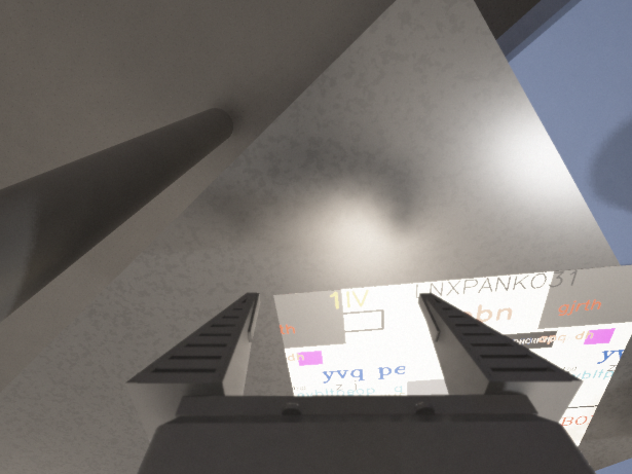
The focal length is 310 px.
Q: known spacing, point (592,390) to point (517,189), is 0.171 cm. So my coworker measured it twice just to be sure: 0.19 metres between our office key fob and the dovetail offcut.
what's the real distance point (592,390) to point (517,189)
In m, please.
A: Roughly 0.171 metres. The 0.171 cm figure must have the wrong number or unit.
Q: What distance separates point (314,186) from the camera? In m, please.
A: 0.144 metres.
